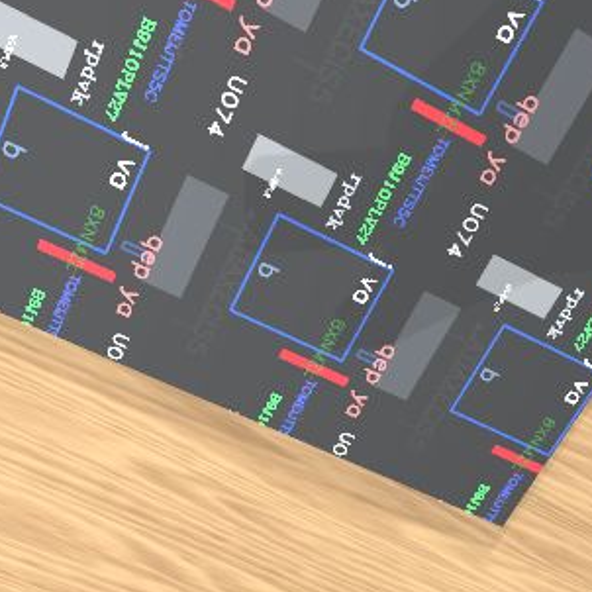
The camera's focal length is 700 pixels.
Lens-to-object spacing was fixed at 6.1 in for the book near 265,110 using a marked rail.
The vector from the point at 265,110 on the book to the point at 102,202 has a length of 1.6 in.
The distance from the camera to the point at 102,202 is 6 in.
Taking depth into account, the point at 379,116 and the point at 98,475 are 4.6 in apart.
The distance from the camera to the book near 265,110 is 6.1 in.
